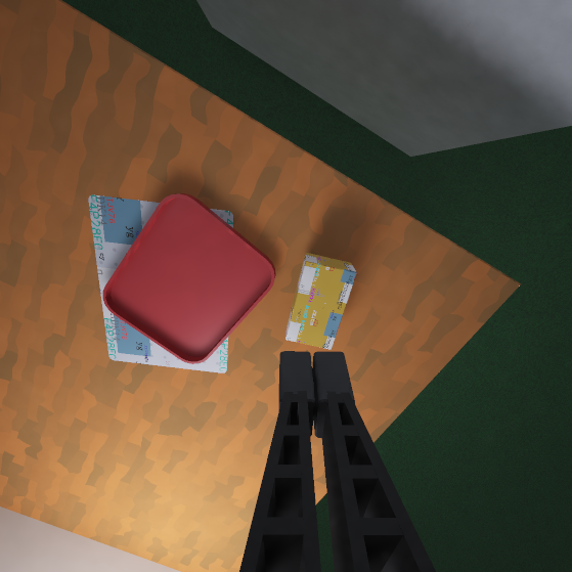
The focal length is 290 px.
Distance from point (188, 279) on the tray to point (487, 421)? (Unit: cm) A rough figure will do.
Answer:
about 197 cm
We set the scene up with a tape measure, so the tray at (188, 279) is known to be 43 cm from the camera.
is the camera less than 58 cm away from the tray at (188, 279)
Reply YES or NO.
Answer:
YES
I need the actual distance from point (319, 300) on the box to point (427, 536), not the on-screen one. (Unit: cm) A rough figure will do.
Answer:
about 263 cm
